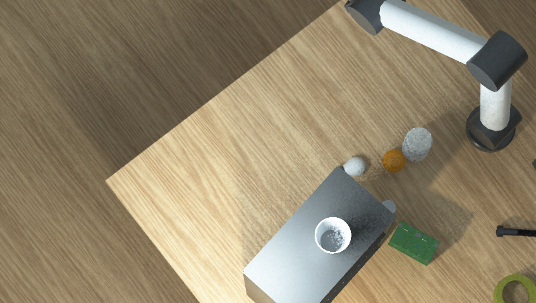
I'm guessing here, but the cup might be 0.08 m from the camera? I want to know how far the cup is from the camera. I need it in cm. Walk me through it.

Physical size ≈ 8.1 cm
Edge pixels: (315, 235), (350, 235)
Size in the image = 350 - 315 = 35 px
Focal length ≈ 1590 px
Distance = focal length * physical size / size in the image = 1590 * 8.1 / 35 = 368.0 cm
